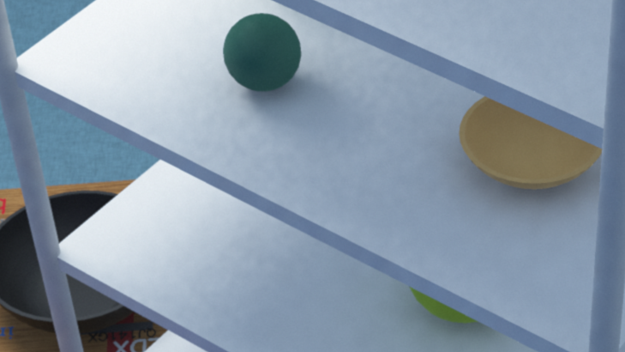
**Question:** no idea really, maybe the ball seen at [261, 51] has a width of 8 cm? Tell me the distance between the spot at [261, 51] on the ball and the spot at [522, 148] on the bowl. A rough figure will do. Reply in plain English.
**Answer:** The segment joining the spot at [261, 51] on the ball and the spot at [522, 148] on the bowl has a length of 15 cm.

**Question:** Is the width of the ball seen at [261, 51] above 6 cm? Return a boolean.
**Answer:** False

